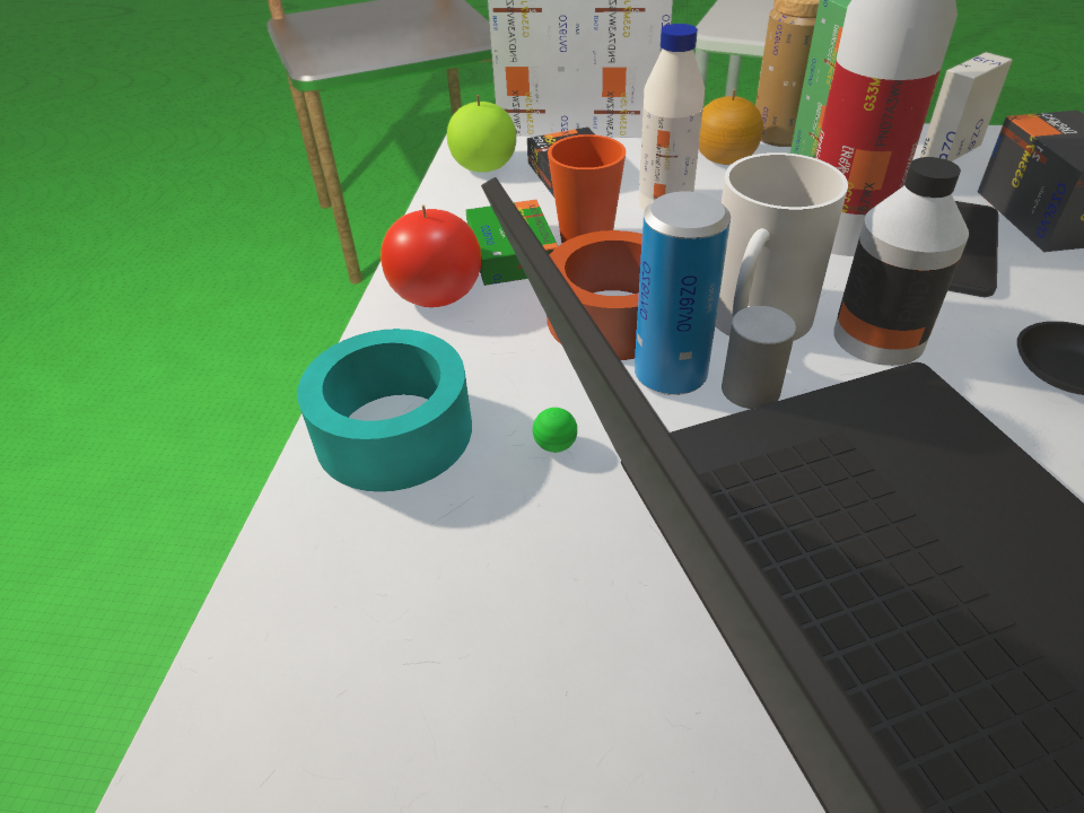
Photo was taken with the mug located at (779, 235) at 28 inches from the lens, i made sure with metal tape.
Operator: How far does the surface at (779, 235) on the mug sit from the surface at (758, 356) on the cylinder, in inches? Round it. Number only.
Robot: 5
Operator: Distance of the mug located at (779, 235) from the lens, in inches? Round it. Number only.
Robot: 28
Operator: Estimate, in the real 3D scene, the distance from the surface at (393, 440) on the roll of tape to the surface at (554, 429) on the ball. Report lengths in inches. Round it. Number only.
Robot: 5
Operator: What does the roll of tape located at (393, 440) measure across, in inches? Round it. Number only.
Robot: 5
